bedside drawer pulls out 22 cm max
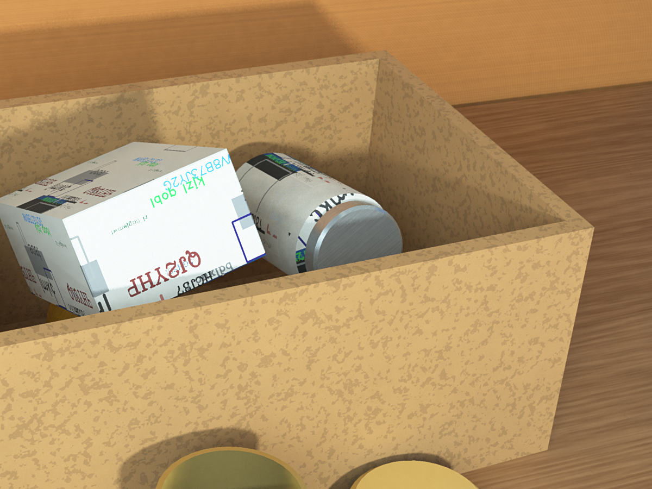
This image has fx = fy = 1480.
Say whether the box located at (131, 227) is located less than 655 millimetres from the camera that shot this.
nope
